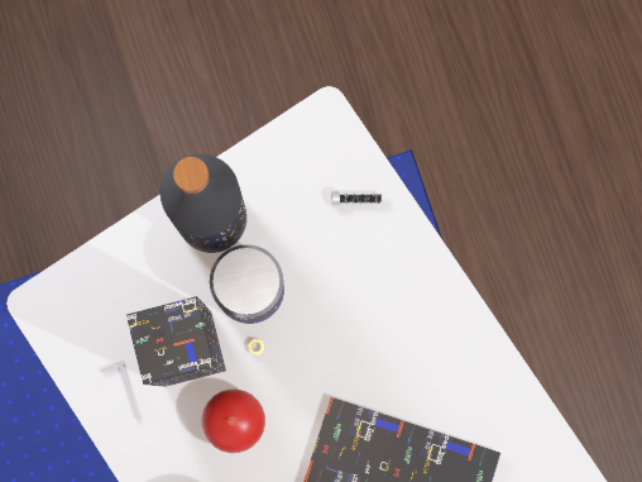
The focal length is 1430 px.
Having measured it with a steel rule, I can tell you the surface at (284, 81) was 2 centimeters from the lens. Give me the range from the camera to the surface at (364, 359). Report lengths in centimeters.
Approximately 152 centimeters
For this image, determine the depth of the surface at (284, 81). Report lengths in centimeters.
That 2 centimeters doesn't fit this picture. I'd estimate 243 centimeters.
